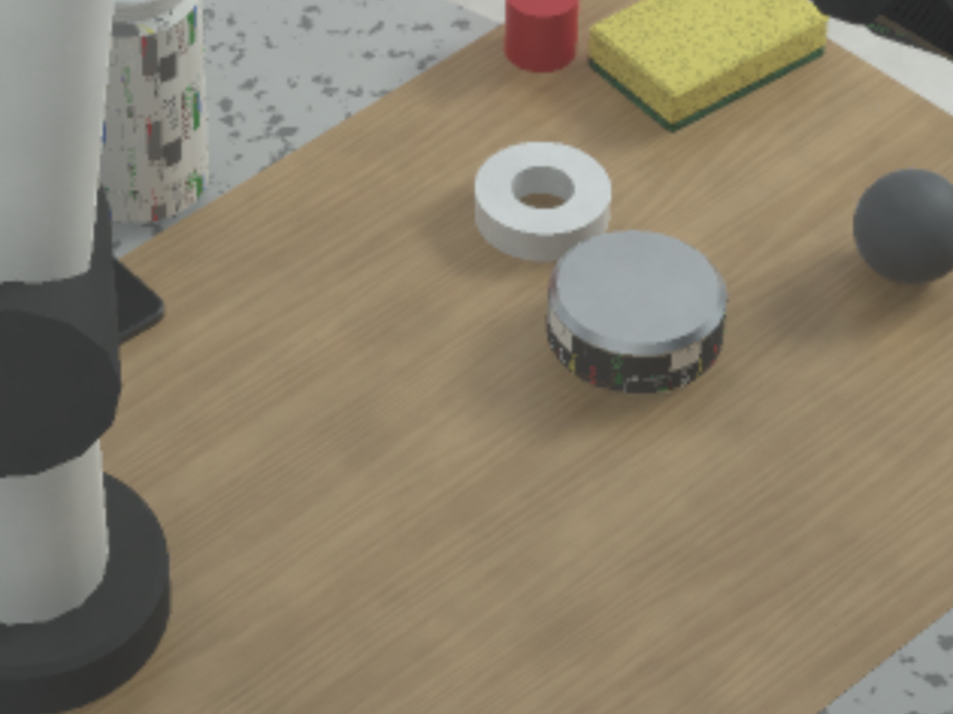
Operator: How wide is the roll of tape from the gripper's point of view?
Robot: 0.07 m
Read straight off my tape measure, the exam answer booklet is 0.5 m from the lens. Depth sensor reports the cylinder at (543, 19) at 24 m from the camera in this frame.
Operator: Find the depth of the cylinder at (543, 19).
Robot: Roughly 1.76 m. The 24 m figure must have the wrong number or unit.
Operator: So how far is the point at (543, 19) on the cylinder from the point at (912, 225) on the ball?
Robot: It comes to 0.24 m.
